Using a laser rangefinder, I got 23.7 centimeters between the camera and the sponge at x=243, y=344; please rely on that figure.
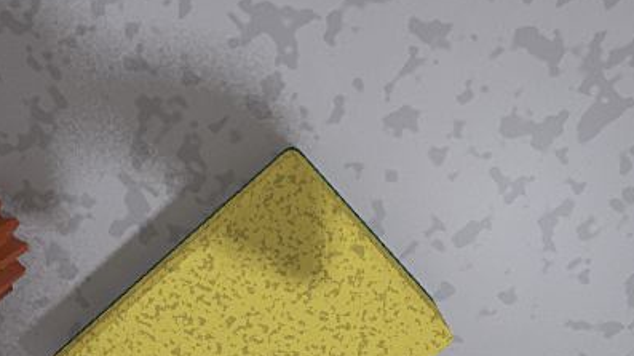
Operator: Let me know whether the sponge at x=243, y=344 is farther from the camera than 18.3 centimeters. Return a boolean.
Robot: true
